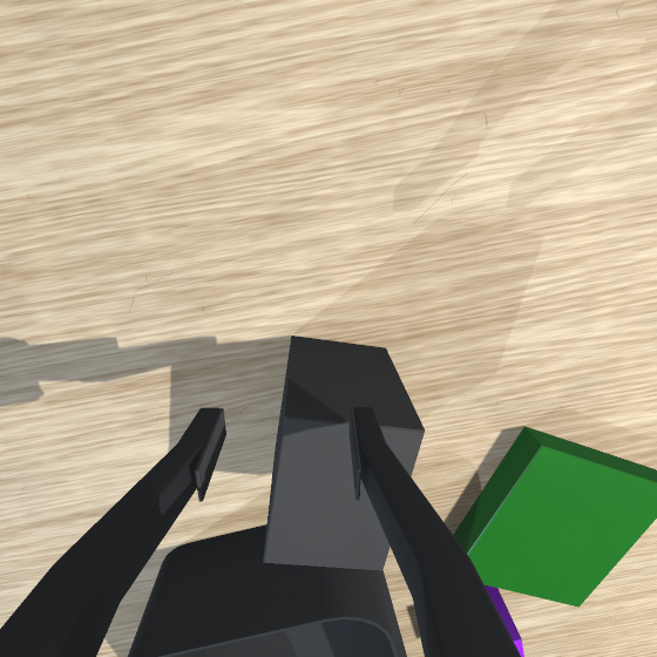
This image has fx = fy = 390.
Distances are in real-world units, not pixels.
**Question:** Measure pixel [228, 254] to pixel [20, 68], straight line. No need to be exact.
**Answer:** About 13 cm.

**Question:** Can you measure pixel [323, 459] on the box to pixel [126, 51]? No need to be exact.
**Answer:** About 21 cm.

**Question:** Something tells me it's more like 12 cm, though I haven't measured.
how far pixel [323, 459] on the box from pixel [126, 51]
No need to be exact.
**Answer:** The distance is about 21 cm.

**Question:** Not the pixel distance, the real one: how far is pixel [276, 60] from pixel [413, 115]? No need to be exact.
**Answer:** About 7 cm.

